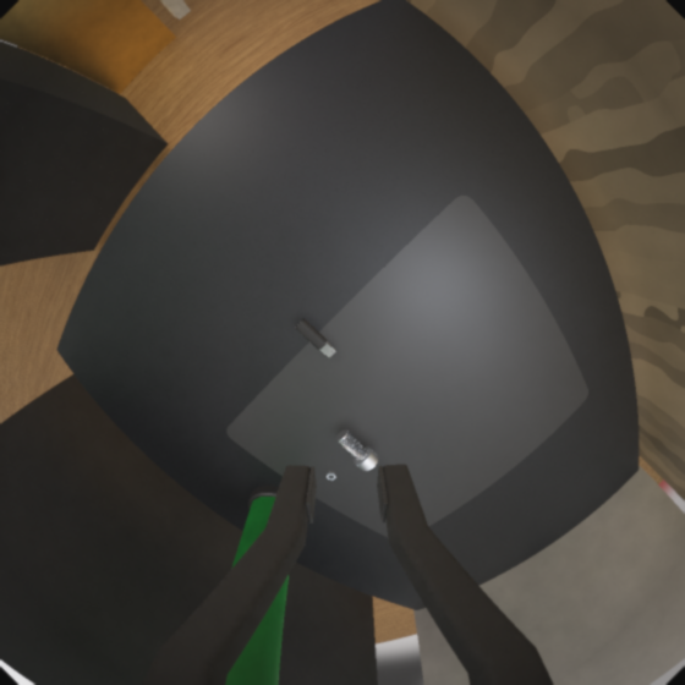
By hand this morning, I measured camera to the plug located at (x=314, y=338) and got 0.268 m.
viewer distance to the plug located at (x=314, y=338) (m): 0.268
